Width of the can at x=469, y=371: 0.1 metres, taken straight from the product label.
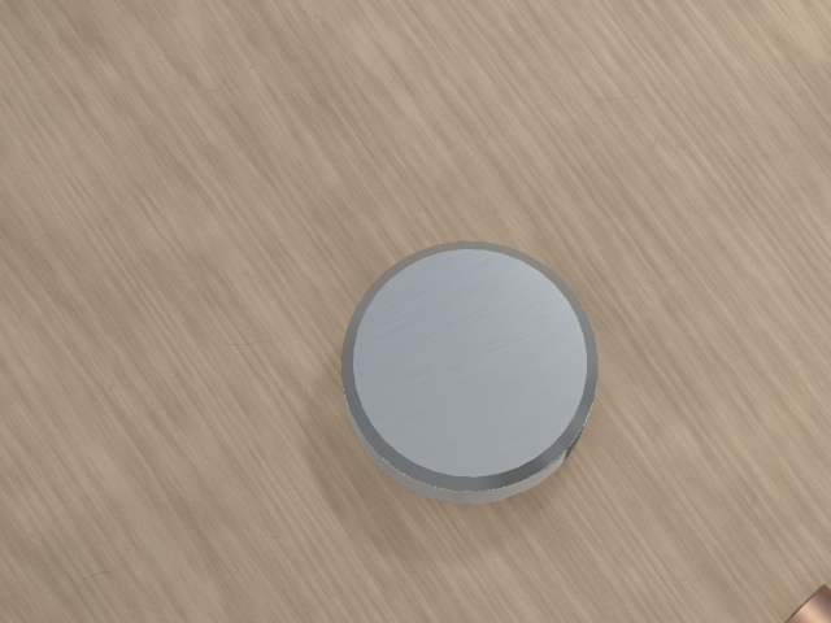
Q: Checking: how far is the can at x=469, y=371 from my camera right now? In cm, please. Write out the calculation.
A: Real size = 10.0 cm, as given
Edge pixels: (342, 373), (597, 373)
Size in the image = 597 - 342 = 255 px
Focal length ≈ 2320 px
Depth = focal length × real size / size in the image = 2320 × 10.0 / 255 = 91.0 cm
